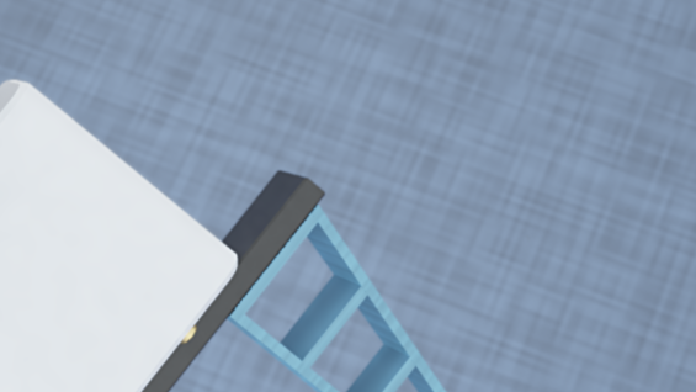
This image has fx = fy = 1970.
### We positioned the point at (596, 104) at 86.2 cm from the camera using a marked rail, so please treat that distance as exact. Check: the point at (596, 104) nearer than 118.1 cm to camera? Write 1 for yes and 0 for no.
1

